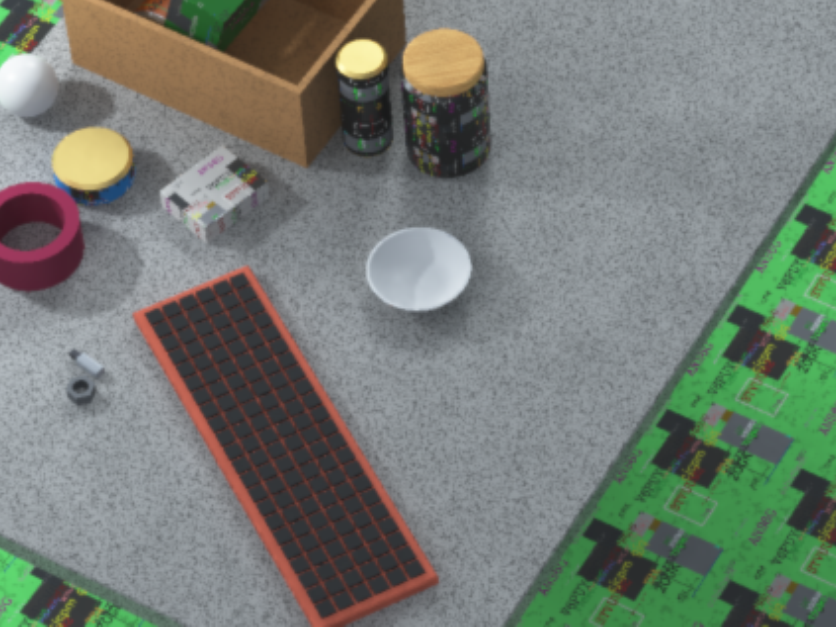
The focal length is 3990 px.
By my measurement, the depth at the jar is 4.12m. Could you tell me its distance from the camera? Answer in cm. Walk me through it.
Distance = 412.0 cm (from the question)
There's nothing to calculate: the depth is 412.0 cm.
